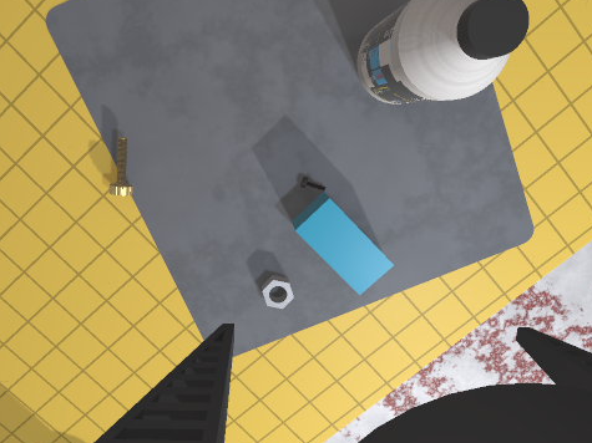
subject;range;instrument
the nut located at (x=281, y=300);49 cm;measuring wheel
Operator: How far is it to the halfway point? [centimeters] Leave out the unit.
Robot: 24.5
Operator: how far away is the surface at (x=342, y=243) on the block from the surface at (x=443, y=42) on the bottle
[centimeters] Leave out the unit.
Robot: 20.7
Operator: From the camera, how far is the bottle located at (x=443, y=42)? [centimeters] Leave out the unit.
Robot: 30.2
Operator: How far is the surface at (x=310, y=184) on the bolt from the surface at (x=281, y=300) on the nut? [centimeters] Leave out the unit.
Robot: 12.7
